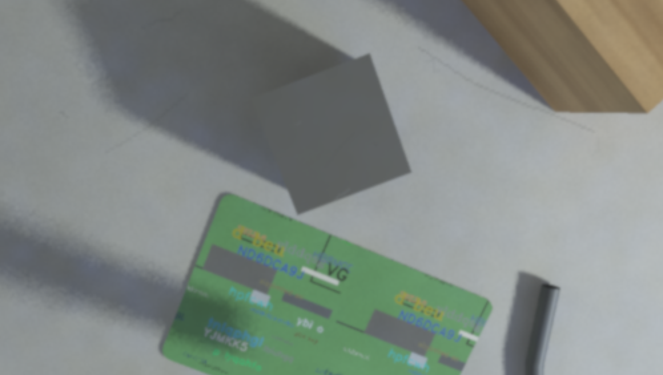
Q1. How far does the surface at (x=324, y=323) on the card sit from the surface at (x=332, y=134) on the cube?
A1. 6.3 cm.

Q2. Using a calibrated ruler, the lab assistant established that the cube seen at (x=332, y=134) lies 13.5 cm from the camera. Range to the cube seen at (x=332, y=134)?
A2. 13.5 cm.

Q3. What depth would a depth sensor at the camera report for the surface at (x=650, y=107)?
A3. 11.4 cm.

